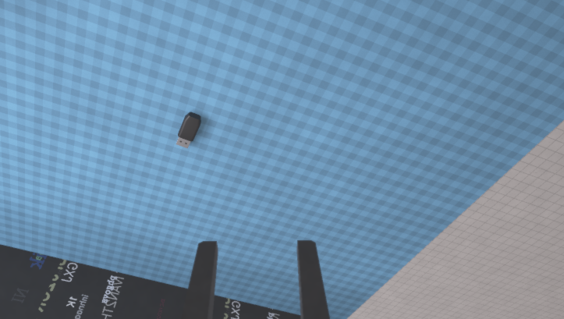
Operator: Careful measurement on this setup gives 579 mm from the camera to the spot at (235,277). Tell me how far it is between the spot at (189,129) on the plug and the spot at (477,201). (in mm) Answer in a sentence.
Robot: As the crow flies, the spot at (189,129) on the plug to the spot at (477,201) is 1619 mm.
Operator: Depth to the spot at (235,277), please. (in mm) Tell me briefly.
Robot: The depth of the spot at (235,277) is 579 mm.
